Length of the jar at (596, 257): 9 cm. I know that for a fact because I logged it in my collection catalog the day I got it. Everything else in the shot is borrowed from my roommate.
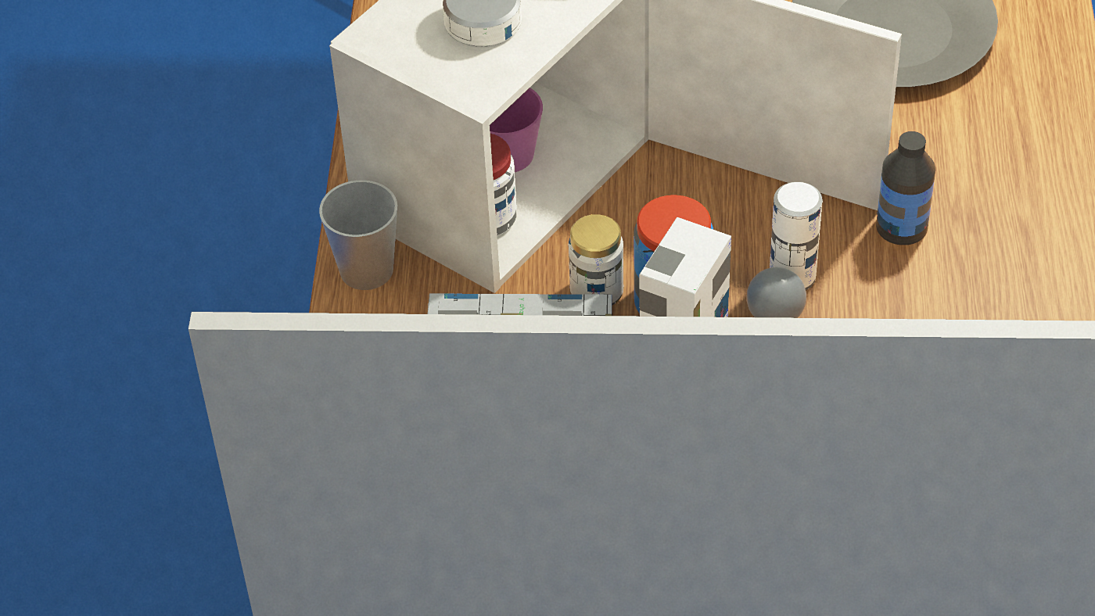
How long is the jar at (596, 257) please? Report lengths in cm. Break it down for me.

Real span ≈ 9.0 cm, as given
There's nothing to calculate: the length is 9.0 cm.
